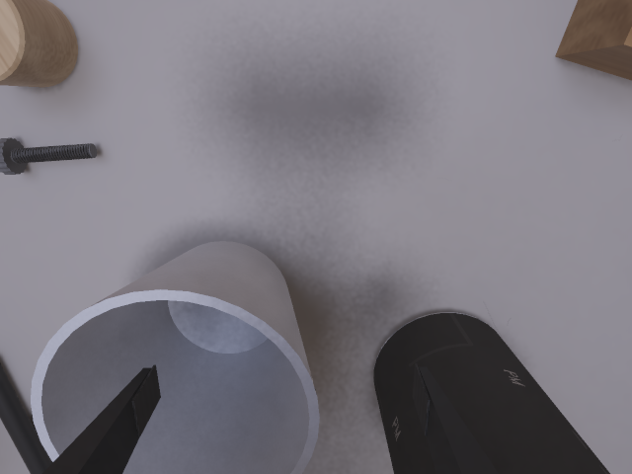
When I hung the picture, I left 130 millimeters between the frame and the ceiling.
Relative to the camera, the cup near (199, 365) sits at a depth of 193 millimeters.
